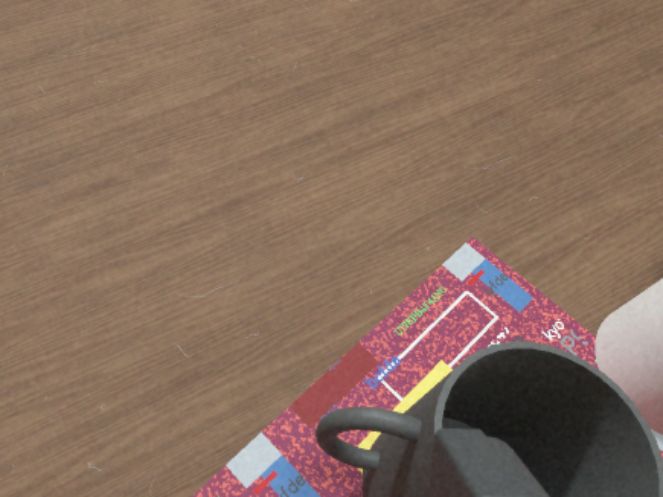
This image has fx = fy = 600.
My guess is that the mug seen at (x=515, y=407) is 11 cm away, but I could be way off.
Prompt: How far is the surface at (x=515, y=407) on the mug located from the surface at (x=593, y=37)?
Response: Going straight from the surface at (x=515, y=407) on the mug to the surface at (x=593, y=37) covers 39 cm.

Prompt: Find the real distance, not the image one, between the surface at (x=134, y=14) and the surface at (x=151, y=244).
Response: A string stretched from the surface at (x=134, y=14) to the surface at (x=151, y=244) would measure 22.2 cm.

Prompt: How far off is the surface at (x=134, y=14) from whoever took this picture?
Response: The z-distance from the camera to the surface at (x=134, y=14) is 48 cm.

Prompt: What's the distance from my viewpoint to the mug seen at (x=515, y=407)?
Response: The mug seen at (x=515, y=407) has a depth from the camera of 31.6 cm.

